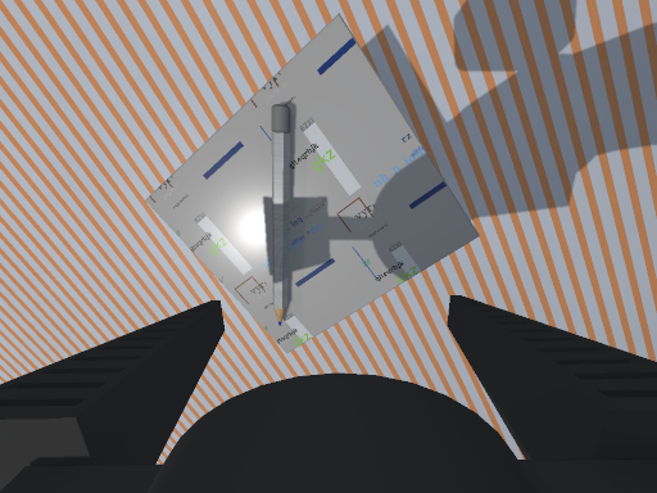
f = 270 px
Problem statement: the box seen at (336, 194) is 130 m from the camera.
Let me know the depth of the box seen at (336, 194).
That 130 m doesn't fit this picture. I'd estimate 131 millimetres.

